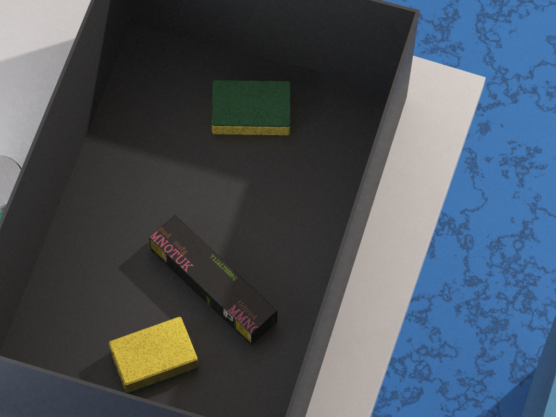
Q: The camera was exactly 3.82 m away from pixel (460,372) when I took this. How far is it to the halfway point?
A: 1.91 m
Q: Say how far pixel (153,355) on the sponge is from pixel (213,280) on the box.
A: 0.14 m
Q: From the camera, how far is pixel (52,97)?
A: 2.6 m
